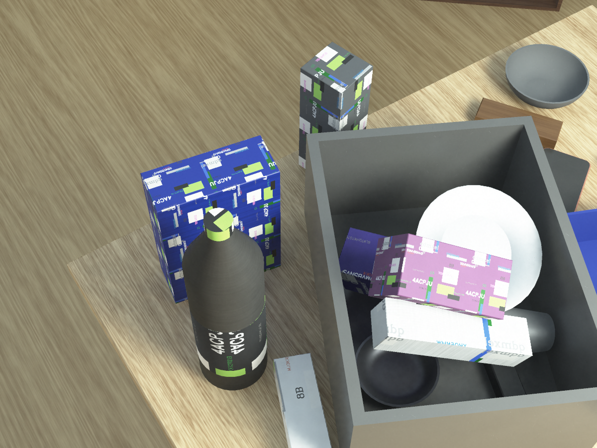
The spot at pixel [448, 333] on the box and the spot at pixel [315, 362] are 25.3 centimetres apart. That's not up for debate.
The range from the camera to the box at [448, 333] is 110.1 centimetres.
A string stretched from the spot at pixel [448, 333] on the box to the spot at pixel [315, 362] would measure 25.3 centimetres.
